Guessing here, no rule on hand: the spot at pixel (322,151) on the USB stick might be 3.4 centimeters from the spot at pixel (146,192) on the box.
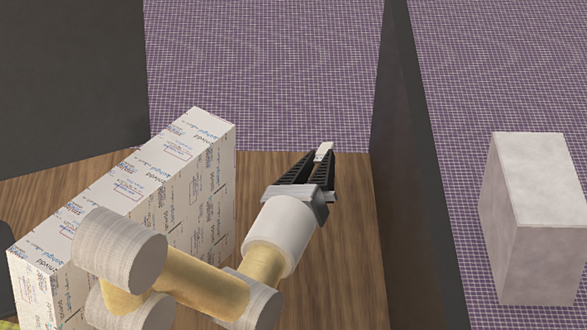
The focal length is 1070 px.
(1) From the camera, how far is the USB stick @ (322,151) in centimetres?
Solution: 130.1 centimeters.
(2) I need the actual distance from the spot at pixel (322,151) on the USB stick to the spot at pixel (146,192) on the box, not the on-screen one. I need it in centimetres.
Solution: 26.8 centimeters.
